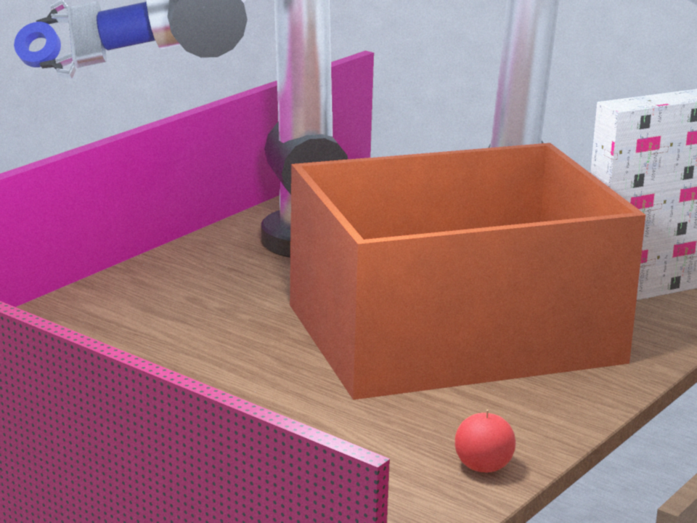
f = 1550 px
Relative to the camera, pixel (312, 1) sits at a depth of 2.3 metres.
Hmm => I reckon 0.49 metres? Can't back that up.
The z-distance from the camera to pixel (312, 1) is 2.3 metres.
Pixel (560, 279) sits 2.04 metres from the camera.
